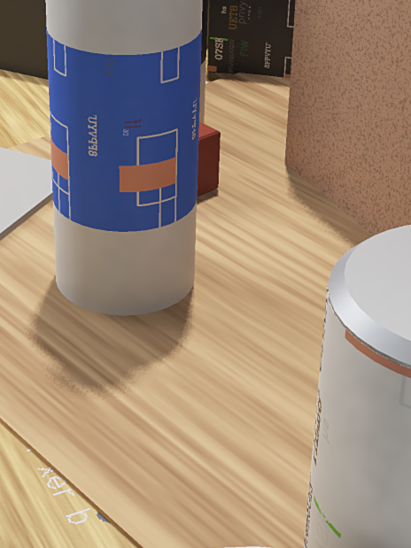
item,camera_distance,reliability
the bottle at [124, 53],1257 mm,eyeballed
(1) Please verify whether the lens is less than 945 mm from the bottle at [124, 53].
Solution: Yes.
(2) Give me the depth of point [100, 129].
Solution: 461 mm.
